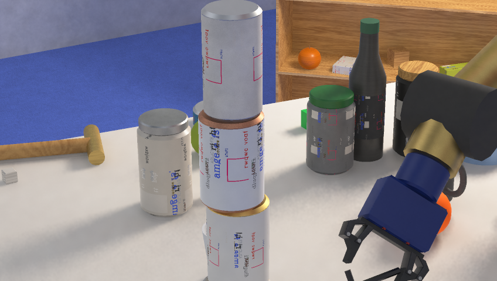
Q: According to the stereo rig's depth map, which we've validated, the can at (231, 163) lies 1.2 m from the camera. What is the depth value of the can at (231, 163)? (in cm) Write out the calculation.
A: Depth ≈ 120.0 cm (from the question)
Answer: 120.0 cm
